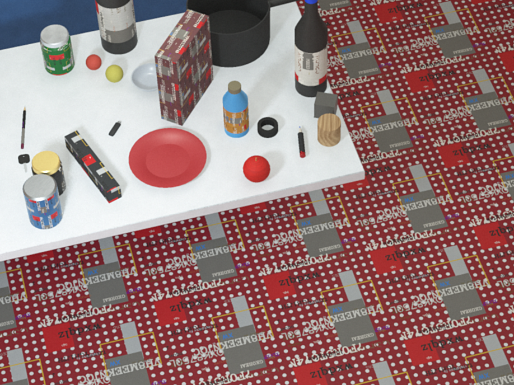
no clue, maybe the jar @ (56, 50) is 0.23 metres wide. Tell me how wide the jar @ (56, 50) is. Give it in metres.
0.07 metres

